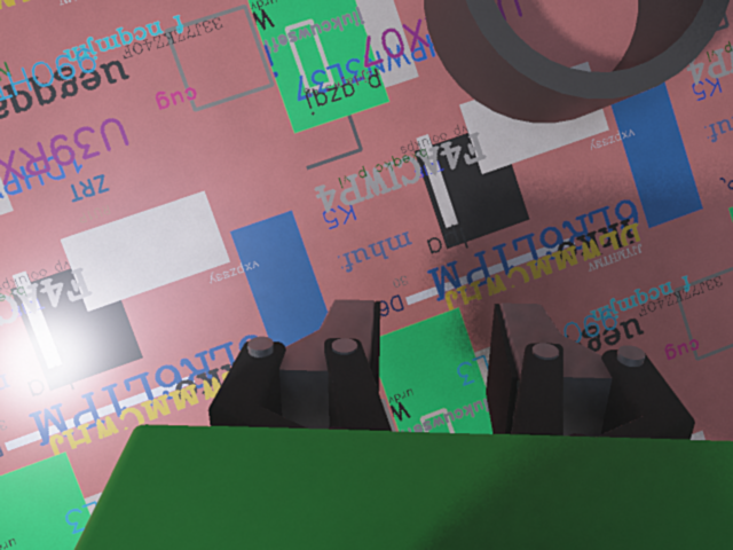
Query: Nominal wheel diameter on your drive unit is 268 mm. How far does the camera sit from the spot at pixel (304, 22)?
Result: ~261 mm
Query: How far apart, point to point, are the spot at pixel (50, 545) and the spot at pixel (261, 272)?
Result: ~125 mm
